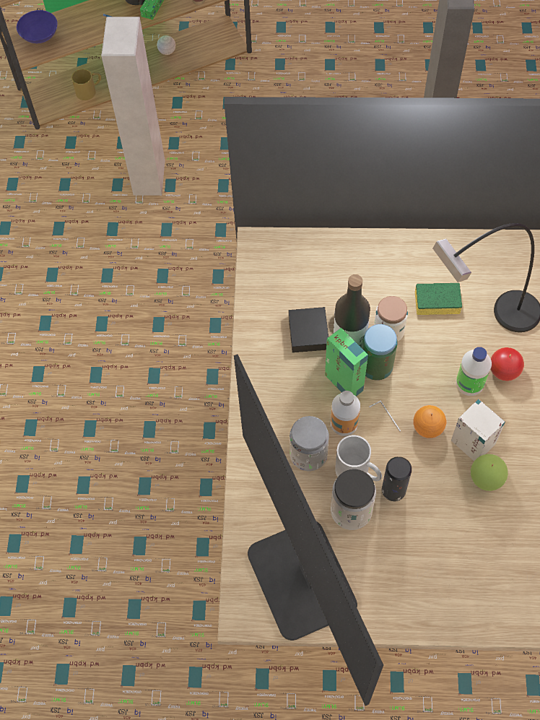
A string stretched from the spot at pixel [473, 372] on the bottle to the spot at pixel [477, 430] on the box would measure 0.5 ft.
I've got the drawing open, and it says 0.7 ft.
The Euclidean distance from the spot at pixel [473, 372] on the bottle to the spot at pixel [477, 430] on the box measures 0.7 ft.
